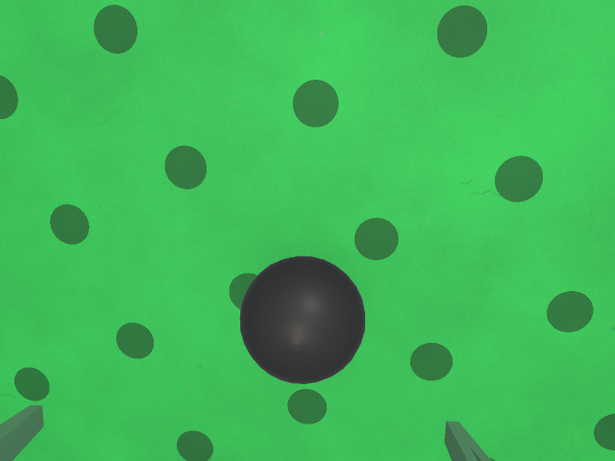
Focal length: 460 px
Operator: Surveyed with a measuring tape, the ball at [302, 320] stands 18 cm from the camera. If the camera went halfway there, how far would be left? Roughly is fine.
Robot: 9 cm
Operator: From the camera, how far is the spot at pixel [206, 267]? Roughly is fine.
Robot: 24 cm
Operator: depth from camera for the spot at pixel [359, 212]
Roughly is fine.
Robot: 22 cm
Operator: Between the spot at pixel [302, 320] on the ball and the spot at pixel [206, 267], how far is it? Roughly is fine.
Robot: 8 cm
